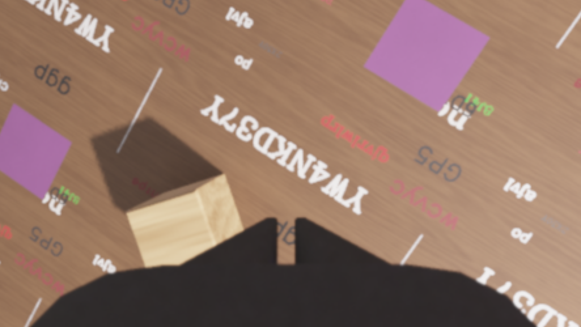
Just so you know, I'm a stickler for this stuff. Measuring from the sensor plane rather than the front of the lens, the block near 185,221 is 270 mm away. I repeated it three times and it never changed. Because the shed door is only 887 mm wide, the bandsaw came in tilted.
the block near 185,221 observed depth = 270 mm
